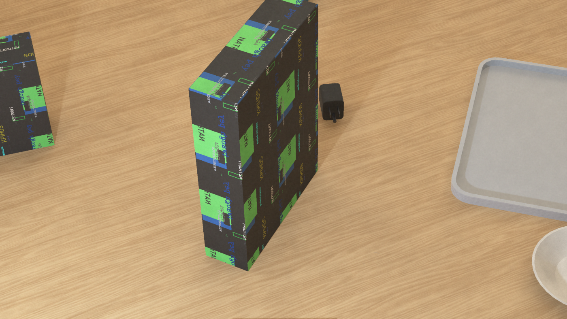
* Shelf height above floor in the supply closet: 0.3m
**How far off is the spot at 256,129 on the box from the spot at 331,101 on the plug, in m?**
About 0.32m, straight-line.

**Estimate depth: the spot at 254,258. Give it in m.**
Approximately 1.41m.

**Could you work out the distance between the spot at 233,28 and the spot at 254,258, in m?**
Estimated: 0.49m.

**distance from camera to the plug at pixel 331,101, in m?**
It's roughly 1.58m from the lens.

